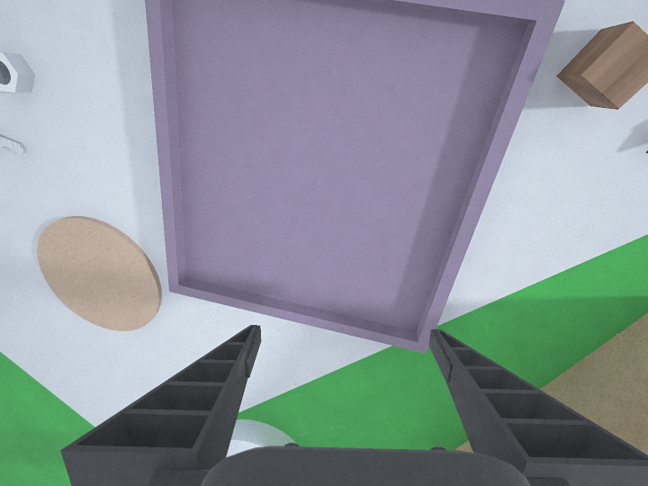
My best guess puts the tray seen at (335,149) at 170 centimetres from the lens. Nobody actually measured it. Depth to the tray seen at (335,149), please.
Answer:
about 17.4 centimetres
